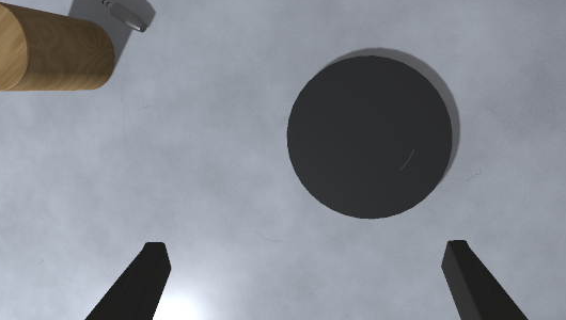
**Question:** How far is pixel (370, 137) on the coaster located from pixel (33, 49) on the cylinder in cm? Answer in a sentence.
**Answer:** Measured point to point, pixel (370, 137) on the coaster and pixel (33, 49) on the cylinder are 18.9 cm apart.

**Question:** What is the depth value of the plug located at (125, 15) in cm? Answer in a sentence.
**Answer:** Measured from the camera, the plug located at (125, 15) is 25.4 cm away.

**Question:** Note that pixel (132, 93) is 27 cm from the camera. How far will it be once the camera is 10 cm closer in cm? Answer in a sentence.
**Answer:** That comes to 17 cm.

